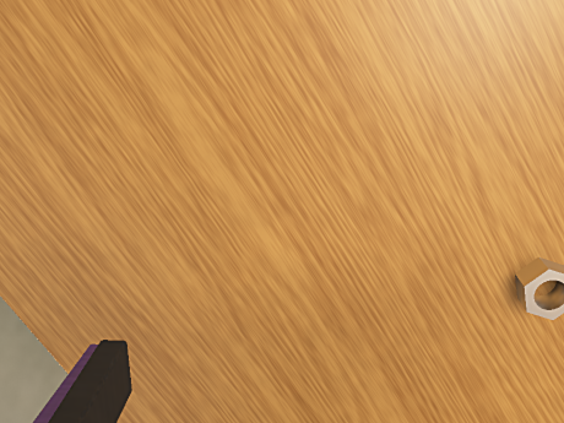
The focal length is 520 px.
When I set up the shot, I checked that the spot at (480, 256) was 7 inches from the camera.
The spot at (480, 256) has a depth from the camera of 7 inches.
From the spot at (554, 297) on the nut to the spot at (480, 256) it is 1 inch.
